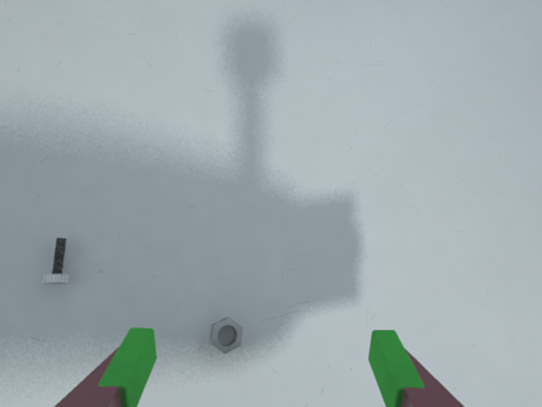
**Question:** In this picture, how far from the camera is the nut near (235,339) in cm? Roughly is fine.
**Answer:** 19 cm

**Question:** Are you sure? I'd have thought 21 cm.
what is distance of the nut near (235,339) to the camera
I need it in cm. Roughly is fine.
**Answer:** 19 cm

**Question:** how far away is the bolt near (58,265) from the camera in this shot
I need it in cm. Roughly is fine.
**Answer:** 17 cm

